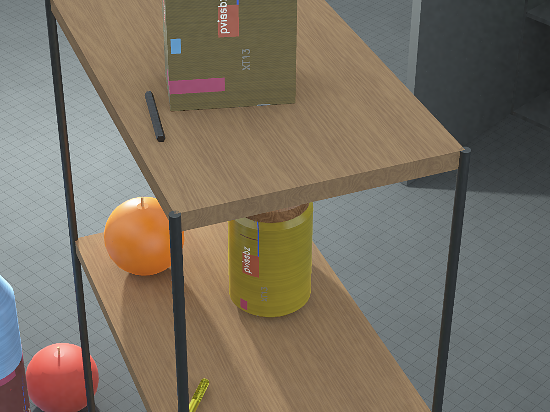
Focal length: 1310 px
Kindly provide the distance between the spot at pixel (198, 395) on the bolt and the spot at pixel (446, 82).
Somewhere around 879 millimeters.
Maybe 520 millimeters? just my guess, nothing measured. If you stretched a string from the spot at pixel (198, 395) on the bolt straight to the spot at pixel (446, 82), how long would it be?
Around 879 millimeters, point to point.
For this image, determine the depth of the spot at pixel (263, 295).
I'd estimate 1200 millimeters.
